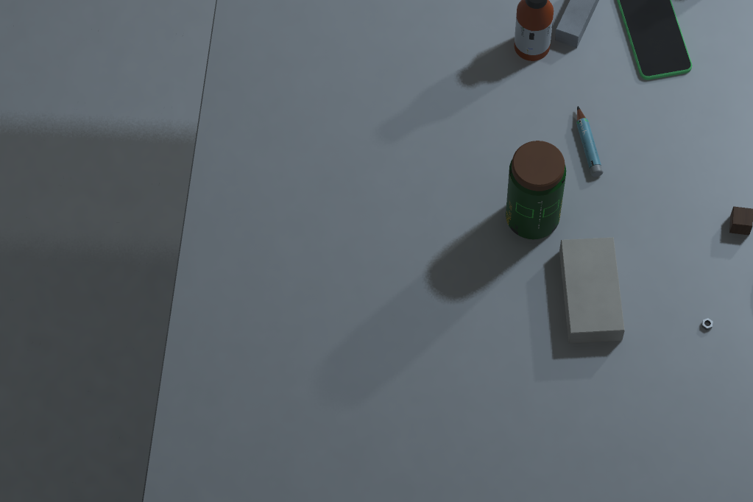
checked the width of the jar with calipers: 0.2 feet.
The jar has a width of 0.2 feet.
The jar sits 6 feet from the camera.
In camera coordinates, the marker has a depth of 6.4 feet.
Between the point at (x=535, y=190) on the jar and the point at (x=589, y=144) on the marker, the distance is 0.6 feet.
